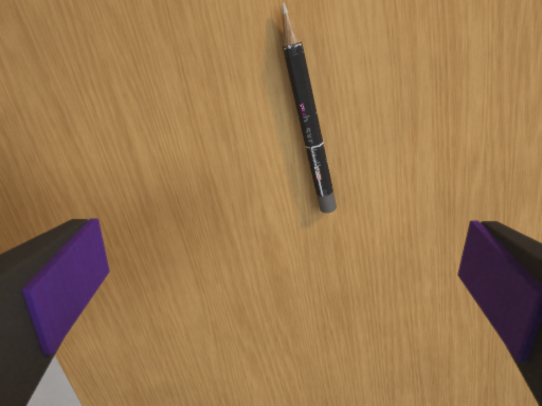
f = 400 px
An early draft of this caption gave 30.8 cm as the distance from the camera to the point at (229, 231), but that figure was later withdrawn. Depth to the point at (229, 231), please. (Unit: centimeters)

26.6 cm

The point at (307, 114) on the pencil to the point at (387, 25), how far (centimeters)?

6.2 cm

